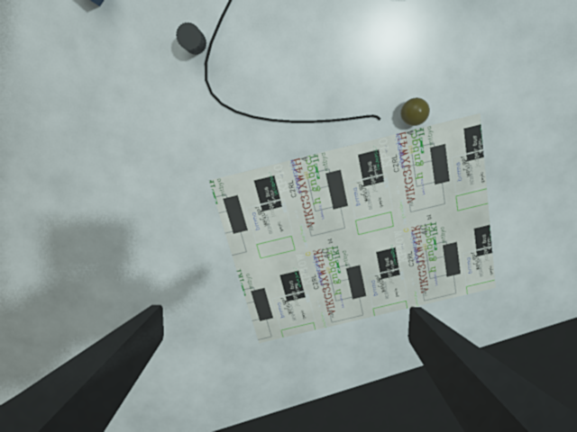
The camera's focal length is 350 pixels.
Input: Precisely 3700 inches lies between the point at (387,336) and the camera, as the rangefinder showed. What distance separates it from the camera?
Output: About 17.4 inches, going by the photo. Is 3700 inches a typo?
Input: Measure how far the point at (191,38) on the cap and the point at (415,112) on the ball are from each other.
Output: roughly 8.7 inches
